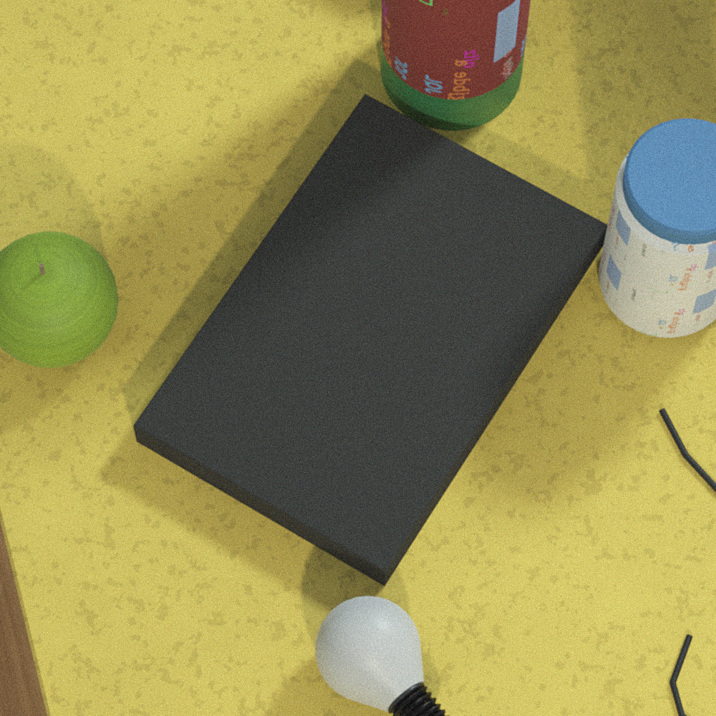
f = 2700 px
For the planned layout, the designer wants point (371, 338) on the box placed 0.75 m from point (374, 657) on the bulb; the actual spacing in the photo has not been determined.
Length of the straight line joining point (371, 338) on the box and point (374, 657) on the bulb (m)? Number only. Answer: 0.2
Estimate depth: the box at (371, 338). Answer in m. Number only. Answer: 1.58
